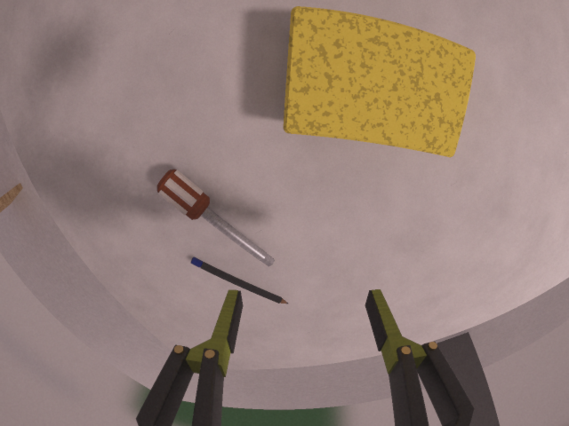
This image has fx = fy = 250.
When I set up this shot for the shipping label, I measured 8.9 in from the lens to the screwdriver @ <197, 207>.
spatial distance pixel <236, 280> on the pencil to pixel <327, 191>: 6.5 in.
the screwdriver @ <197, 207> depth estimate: 8.9 in.
